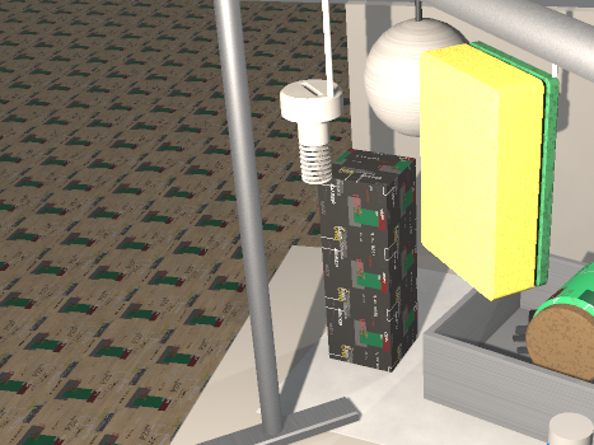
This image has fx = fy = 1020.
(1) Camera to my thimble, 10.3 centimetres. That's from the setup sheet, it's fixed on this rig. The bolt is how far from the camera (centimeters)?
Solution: 61.4
